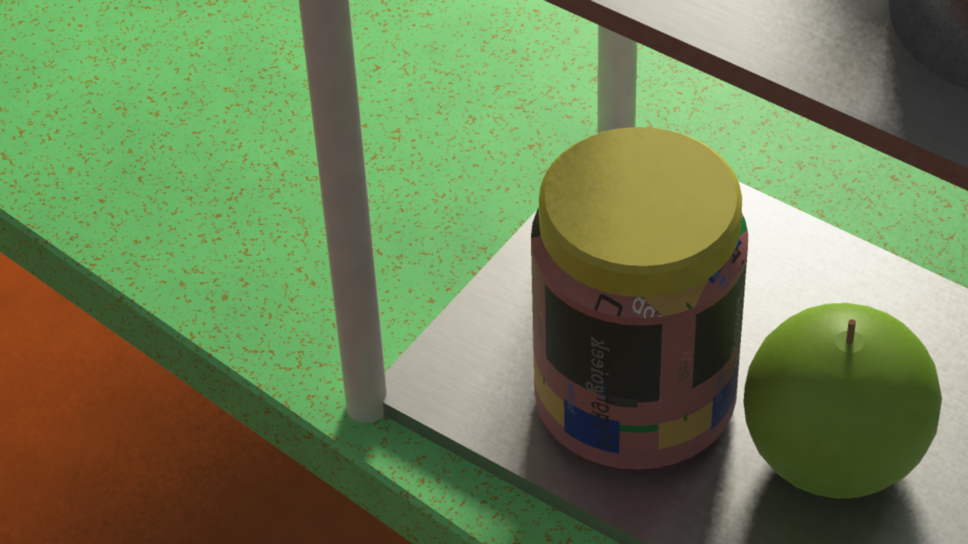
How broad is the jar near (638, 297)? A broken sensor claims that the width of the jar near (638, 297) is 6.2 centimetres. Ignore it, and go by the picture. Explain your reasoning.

Depth: about 82.2 cm
Edges: (532, 298), (744, 298)
Size in the image = 744 - 532 = 212 px
Focal length: about 2420 px
Actual size = depth * size in the image / focal length = 82.2 * 212 / 2420 = 7.2 cm
